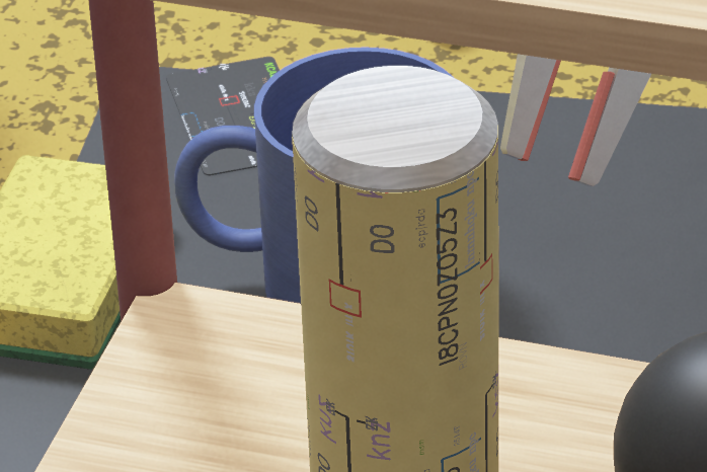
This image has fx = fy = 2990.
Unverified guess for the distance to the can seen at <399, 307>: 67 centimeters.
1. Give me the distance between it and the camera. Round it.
Roughly 77 centimeters
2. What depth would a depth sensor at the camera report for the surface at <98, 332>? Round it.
Roughly 127 centimeters
